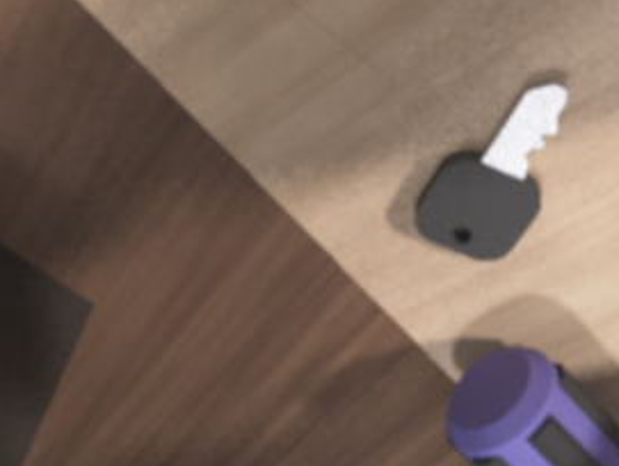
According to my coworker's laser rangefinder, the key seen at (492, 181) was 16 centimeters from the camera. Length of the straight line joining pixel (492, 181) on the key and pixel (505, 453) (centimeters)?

4.6

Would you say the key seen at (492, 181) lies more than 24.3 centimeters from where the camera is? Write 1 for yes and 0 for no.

0

